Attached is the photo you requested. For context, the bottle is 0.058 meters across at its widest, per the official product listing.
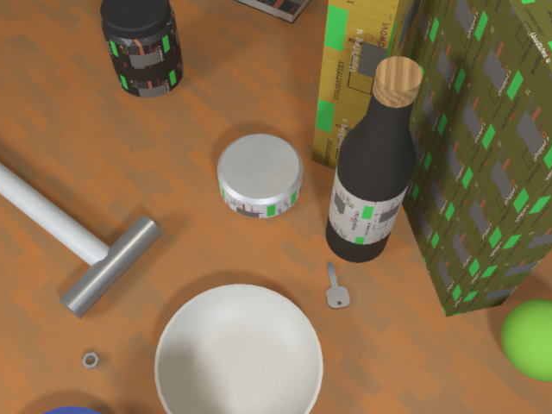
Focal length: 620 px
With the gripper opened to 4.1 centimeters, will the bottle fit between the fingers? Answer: Nope.
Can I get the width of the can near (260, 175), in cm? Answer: 8.2 centimeters.
